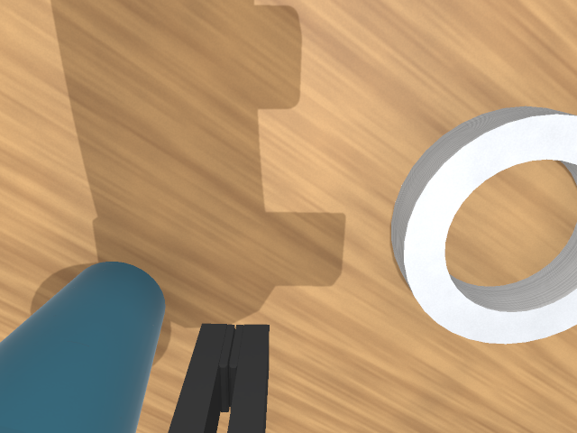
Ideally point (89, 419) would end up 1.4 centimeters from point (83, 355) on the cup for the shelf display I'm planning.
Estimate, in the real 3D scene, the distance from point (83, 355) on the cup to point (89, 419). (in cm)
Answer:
approx. 2.5 centimeters
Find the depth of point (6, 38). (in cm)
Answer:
approx. 18.5 centimeters
